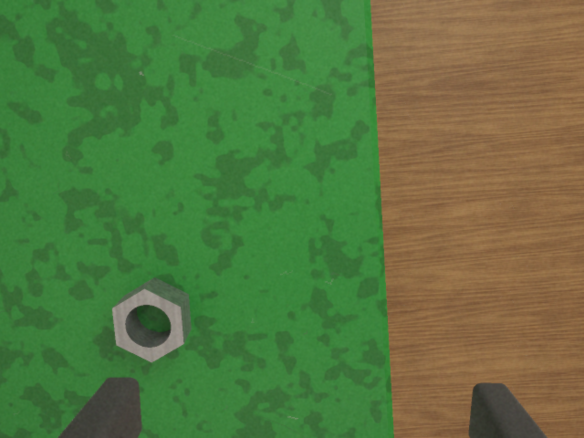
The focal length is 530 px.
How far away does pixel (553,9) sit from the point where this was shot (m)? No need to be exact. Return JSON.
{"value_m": 0.75}

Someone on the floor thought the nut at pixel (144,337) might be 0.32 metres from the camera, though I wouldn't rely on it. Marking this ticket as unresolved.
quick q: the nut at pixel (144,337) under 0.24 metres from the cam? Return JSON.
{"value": true}

